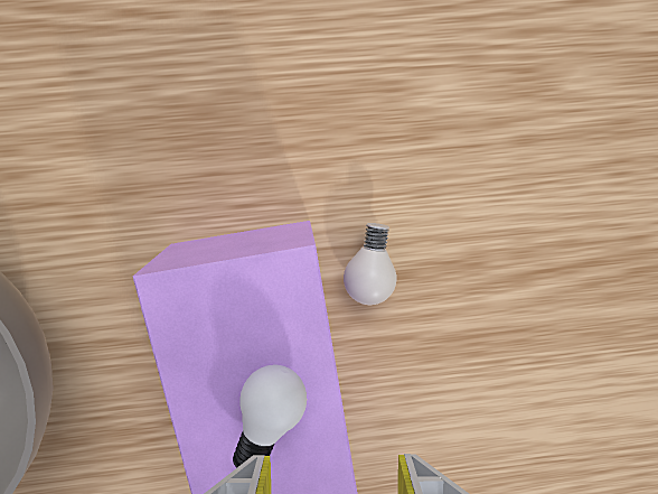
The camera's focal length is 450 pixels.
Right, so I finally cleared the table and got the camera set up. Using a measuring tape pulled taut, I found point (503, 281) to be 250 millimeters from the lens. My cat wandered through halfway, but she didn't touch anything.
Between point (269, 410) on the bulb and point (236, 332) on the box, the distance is 35 millimeters.
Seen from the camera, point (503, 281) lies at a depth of 250 millimeters.
